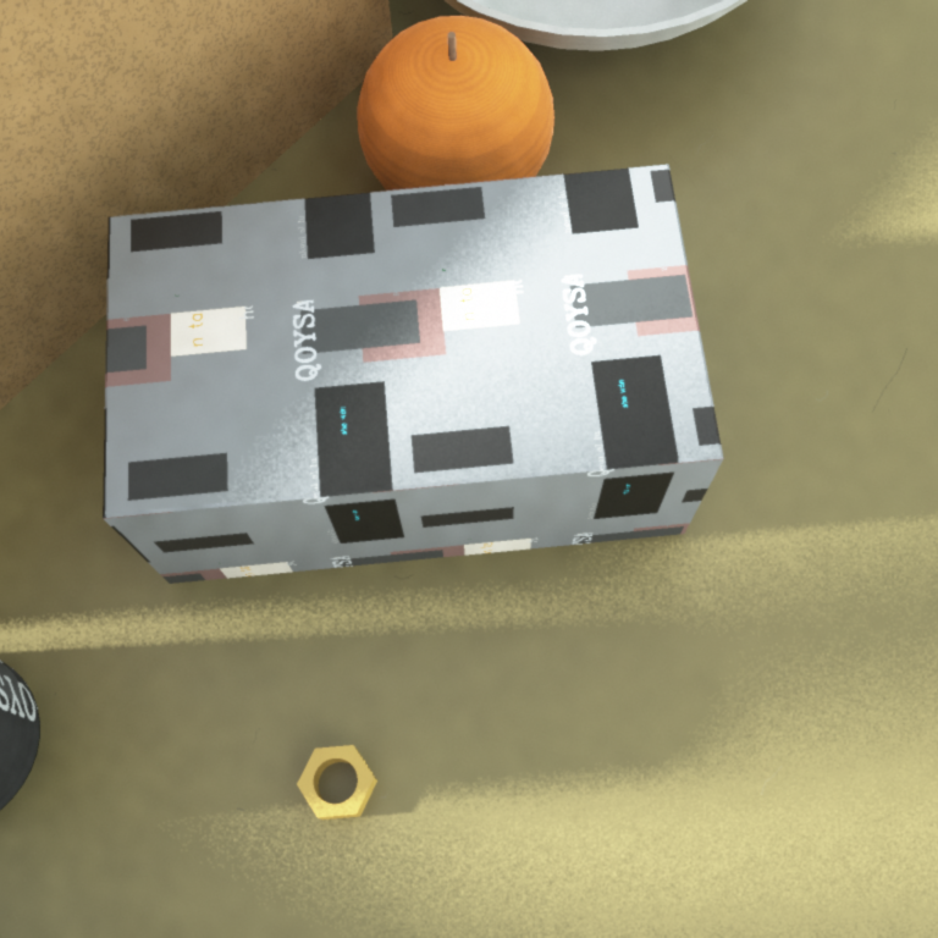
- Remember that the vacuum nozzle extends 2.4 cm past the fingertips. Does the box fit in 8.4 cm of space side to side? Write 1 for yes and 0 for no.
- 0
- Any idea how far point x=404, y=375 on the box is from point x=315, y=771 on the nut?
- 11.7 cm
